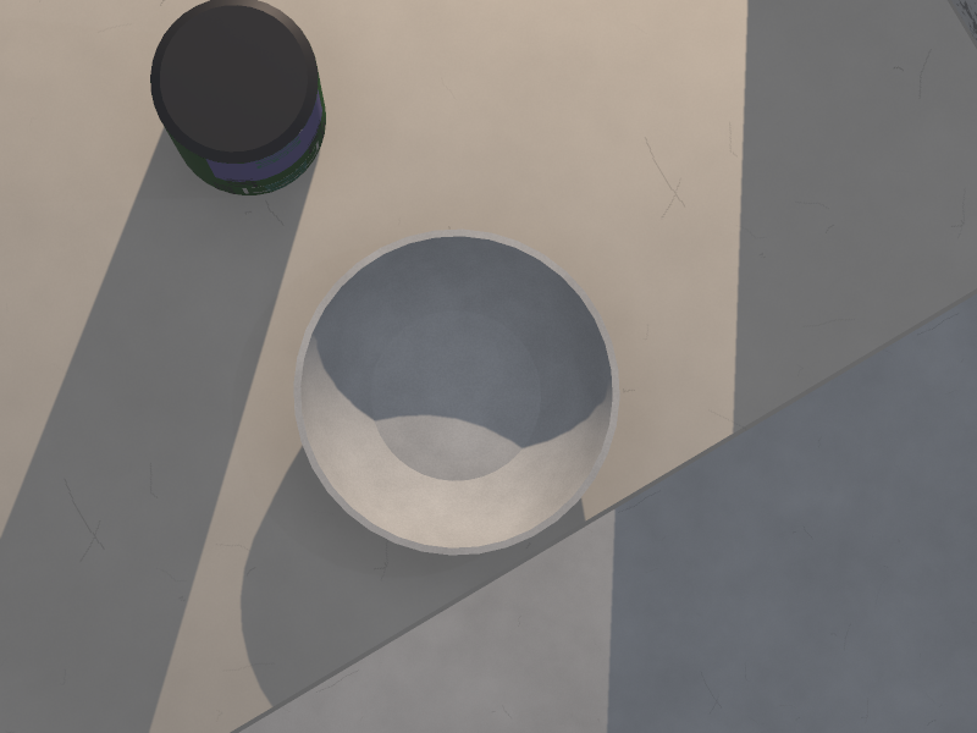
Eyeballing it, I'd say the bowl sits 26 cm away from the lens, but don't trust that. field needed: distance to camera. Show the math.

True span ≈ 13.5 cm
Opposite edges: (341, 277), (570, 506)
Span in pixels = √((570 − 341)² + (506 − 277)²) = 324 px
Focal length ≈ 3230 px
Distance = focal length × true span / span in pixels = 3230 × 13.5 / 324 = 134.6 cm
